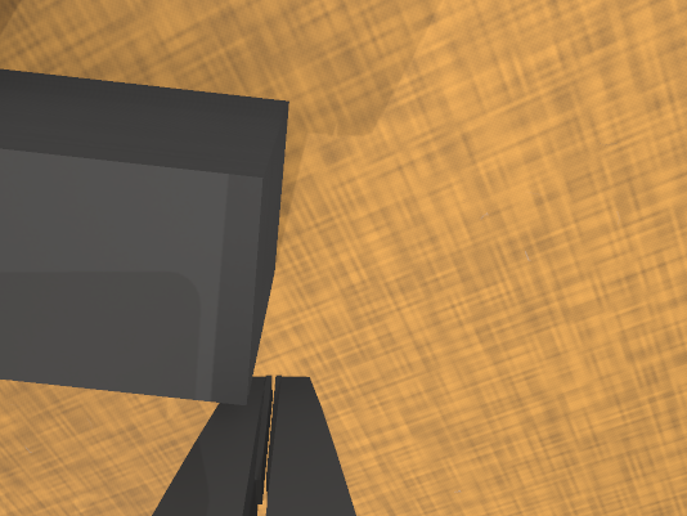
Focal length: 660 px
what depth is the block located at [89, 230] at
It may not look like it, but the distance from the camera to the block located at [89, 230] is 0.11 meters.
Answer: 0.11 meters
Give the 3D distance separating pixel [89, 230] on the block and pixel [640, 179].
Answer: About 0.128 meters
